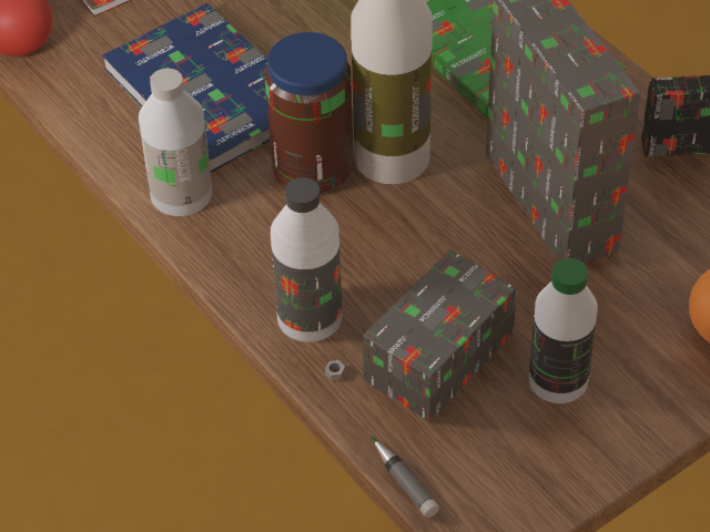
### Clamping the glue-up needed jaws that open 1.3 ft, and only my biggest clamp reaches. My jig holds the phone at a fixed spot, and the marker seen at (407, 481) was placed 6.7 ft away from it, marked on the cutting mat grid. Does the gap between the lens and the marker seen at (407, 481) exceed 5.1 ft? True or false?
True.

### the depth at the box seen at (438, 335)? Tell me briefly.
6.9 ft.

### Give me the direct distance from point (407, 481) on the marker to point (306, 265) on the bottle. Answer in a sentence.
I get 0.9 ft.

